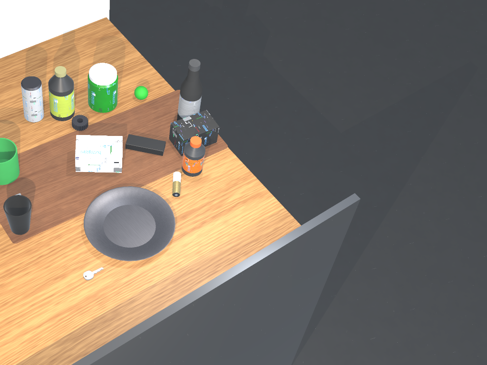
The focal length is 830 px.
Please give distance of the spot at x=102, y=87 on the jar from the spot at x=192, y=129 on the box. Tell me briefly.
Somewhere around 0.27 meters.
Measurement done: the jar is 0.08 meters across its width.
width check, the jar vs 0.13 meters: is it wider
no
